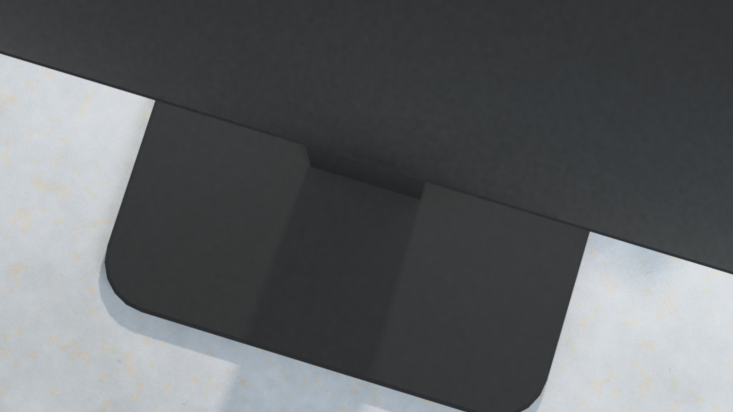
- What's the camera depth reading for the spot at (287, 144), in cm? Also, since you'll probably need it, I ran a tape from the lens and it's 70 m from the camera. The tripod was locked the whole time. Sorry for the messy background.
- That 70 m doesn't fit this picture. I'd estimate 69.9 centimetres.
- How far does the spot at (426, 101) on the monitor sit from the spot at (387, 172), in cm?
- Approx. 22.6 centimetres.
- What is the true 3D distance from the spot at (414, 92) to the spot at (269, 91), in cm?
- Approx. 8 centimetres.
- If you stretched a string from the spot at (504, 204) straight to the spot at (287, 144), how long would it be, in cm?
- Approx. 16.4 centimetres.
